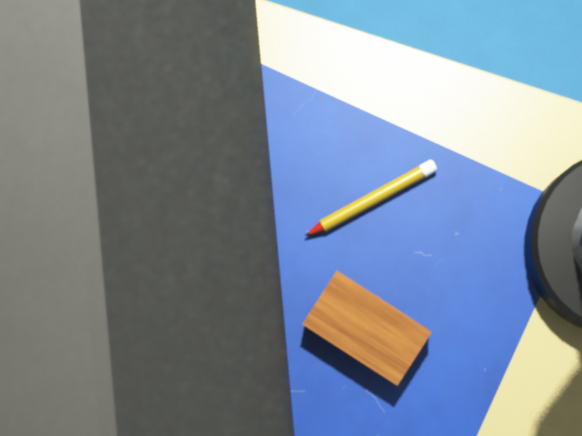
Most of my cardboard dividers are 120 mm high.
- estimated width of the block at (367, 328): 49 mm.
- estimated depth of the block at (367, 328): 621 mm.
